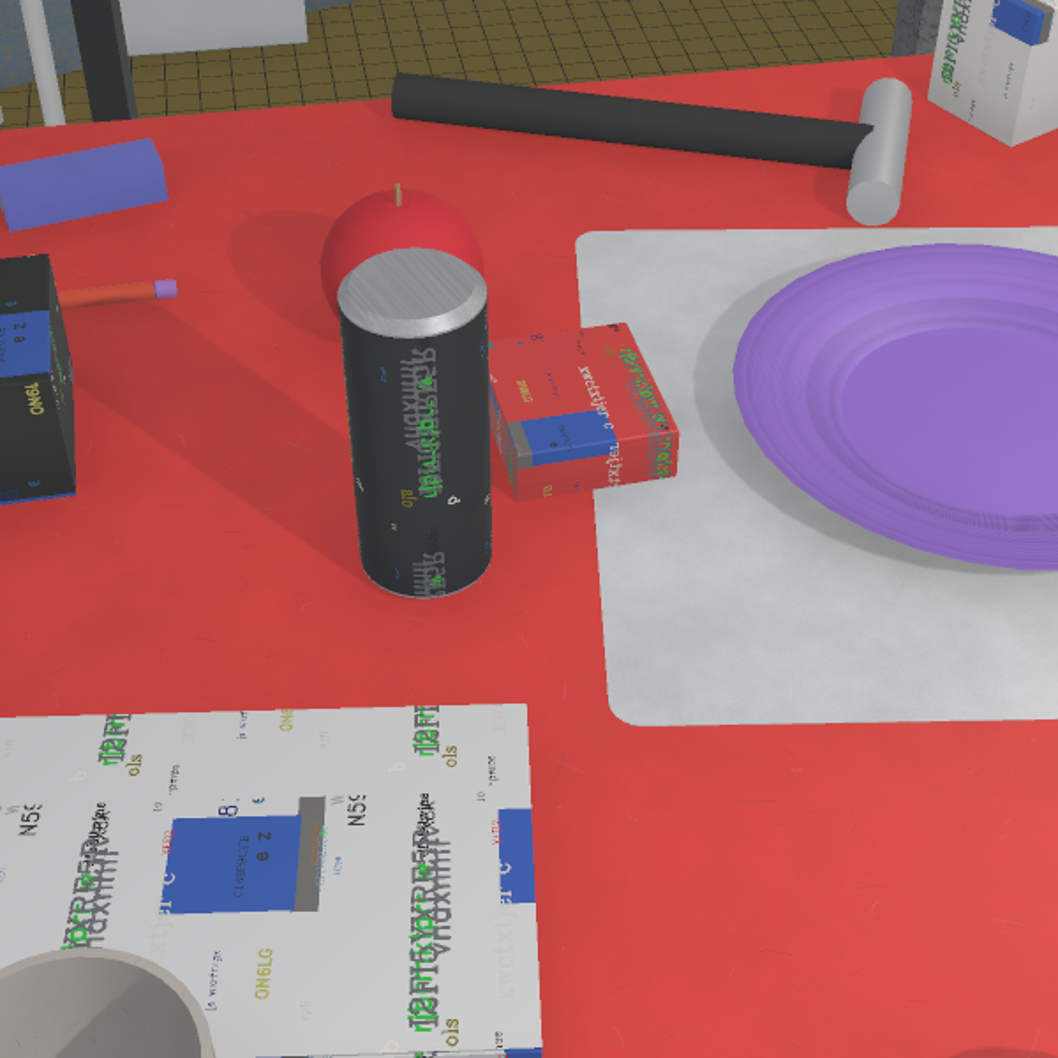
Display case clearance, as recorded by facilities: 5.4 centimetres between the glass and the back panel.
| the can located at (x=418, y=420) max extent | 14 centimetres |
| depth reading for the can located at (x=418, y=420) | 63 centimetres |
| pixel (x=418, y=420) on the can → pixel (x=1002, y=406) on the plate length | 29 centimetres |
